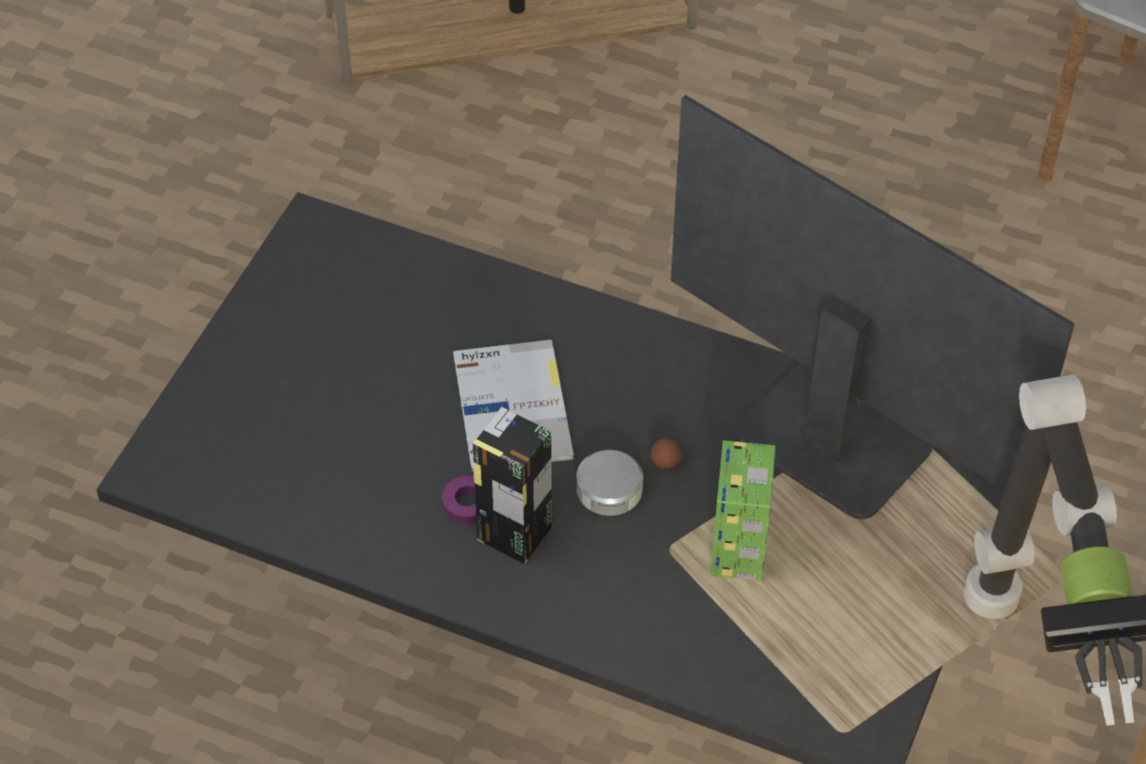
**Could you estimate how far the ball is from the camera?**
Its depth is about 9.9 ft.

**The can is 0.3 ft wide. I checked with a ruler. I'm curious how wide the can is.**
0.3 ft

